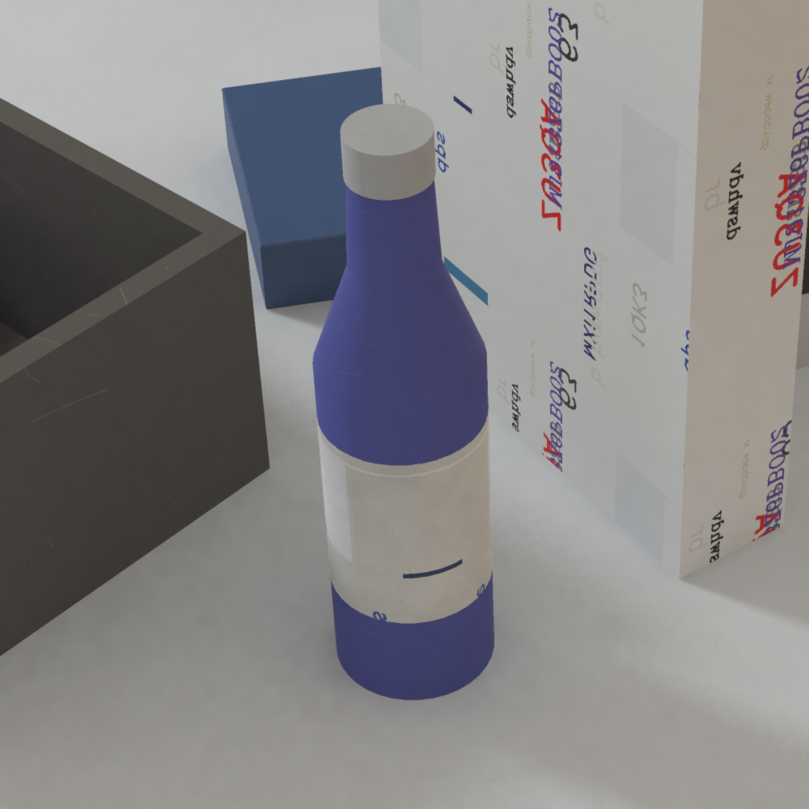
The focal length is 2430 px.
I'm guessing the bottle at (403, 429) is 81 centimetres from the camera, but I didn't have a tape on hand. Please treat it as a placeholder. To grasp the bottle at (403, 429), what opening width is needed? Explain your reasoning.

Depth ≈ 83.3 cm
Edges: (315, 405), (487, 398)
Apparent size = √((487 − 315)² + (405 − 398)²) = 172 px
Physical size = depth × apparent size / focal length = 83.3 × 172 / 2430 = 5.9 cm
